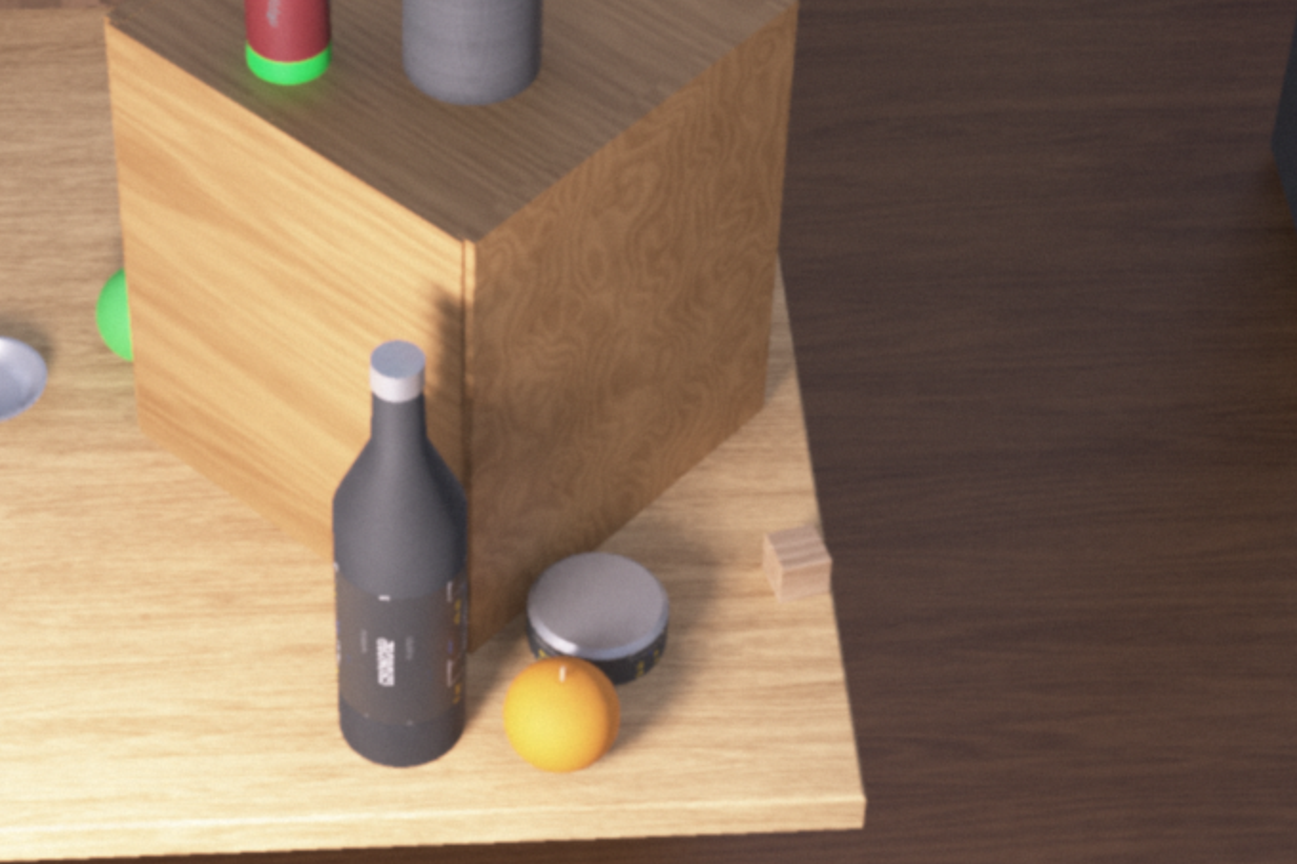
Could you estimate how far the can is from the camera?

Close to 2.22 m.

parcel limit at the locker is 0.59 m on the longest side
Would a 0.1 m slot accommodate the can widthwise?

Yes

